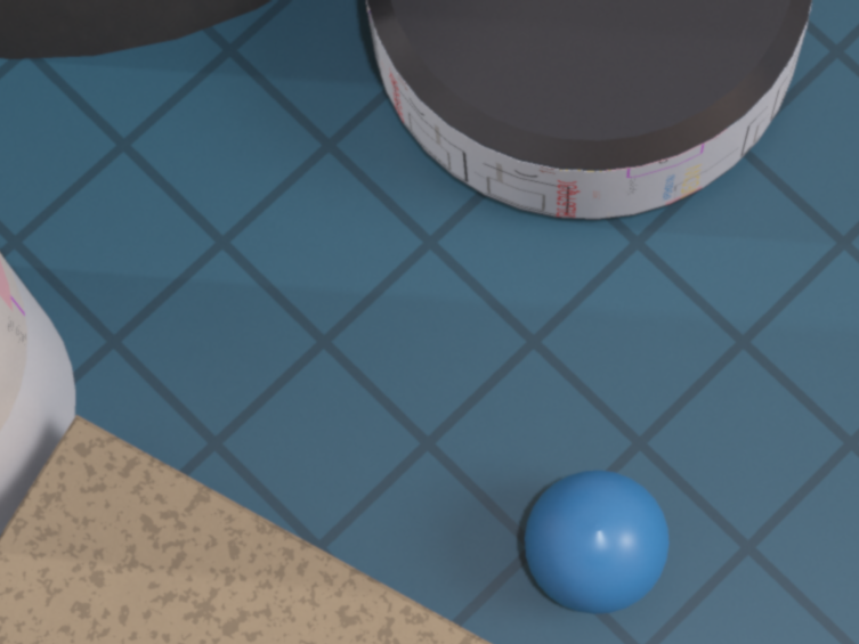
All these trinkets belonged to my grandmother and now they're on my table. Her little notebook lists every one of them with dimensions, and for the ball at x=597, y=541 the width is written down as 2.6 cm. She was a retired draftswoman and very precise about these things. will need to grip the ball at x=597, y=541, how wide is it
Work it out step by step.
Physical span = 2.6 cm (as stated)
There's nothing to calculate: the width is 2.6 cm.
